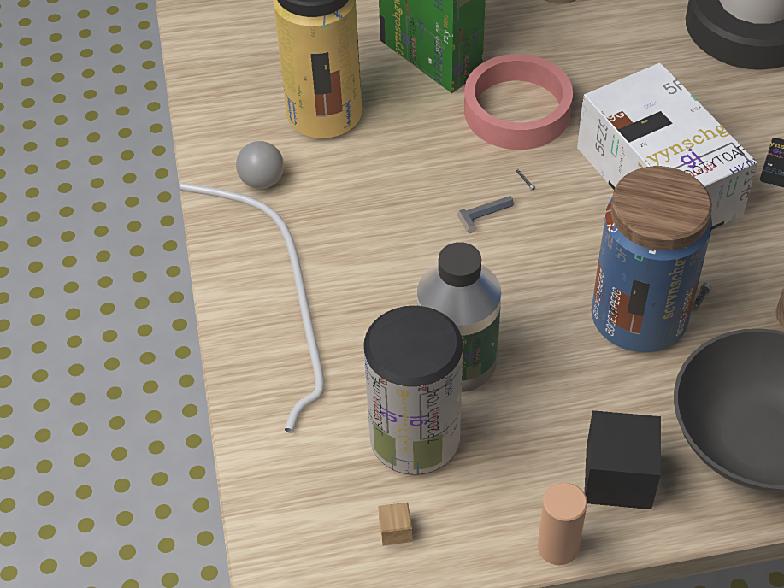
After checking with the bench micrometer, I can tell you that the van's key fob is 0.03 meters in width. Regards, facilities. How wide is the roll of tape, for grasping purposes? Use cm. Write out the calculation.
Distance from the camera ≈ 119.0 cm
Edge pixels: (464, 101), (571, 101)
Size in the image = 571 - 464 = 107 px
Focal length ≈ 1390 px
Real size = distance from the camera · size in the image / focal length = 119.0 · 107 / 1390 = 9.2 cm
